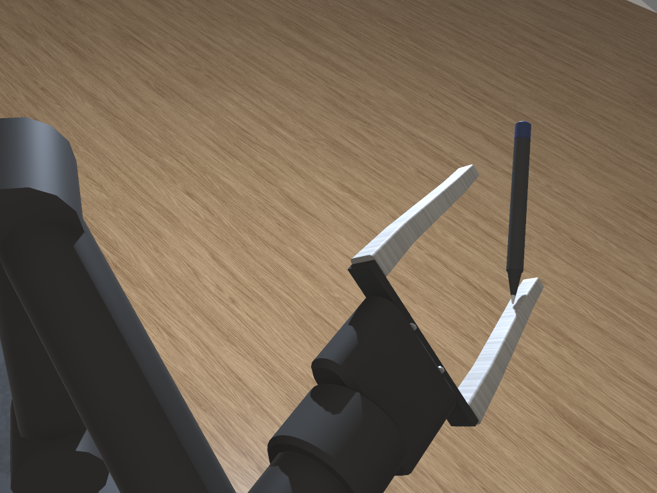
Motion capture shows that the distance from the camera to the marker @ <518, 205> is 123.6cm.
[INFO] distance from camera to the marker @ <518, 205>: 123.6cm
